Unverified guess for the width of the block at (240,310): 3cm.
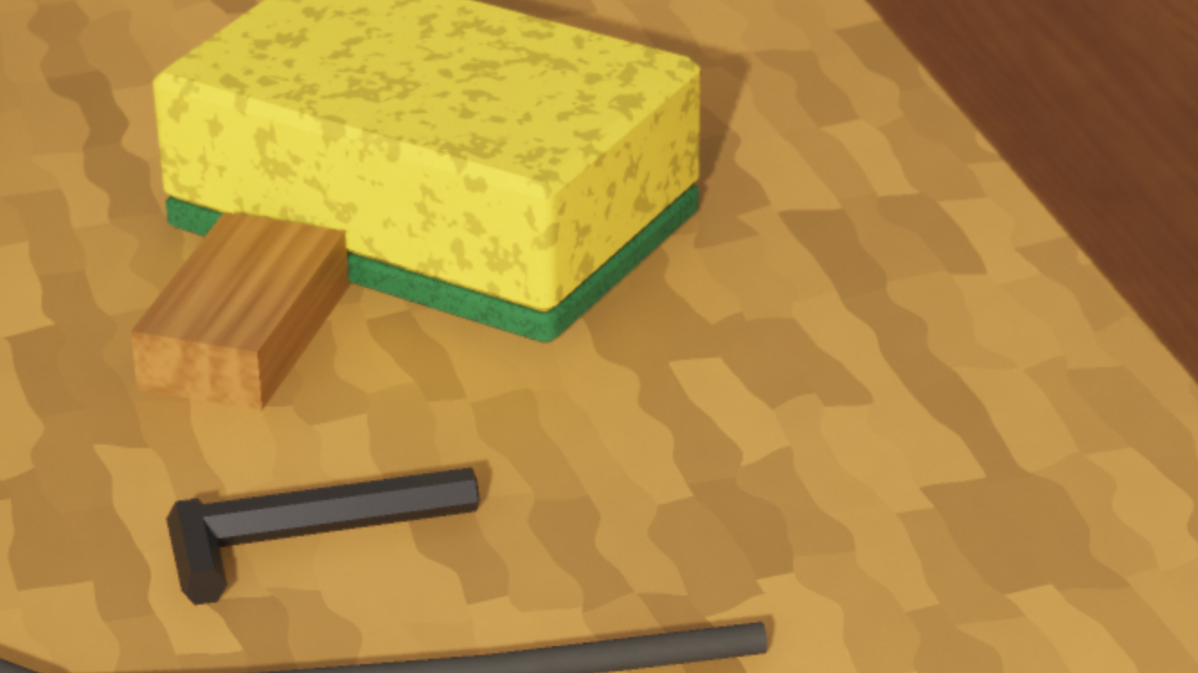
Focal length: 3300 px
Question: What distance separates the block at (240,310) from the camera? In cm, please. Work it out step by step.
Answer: Actual size: about 2.7 cm
Edge pixels: (182, 268), (301, 352)
Apparent size = sqrt((301 - 182)^2 + (352 - 268)^2) = 146 px
Depth = focal length * actual size / apparent size = 3300 * 2.7 / 146 = 61.0 cm
